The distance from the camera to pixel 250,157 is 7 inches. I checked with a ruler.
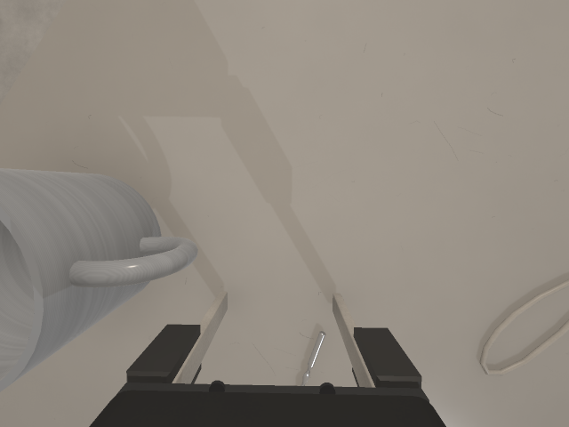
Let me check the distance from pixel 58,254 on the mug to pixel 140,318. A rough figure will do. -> 4 inches.
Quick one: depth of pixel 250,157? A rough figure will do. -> 7 inches.
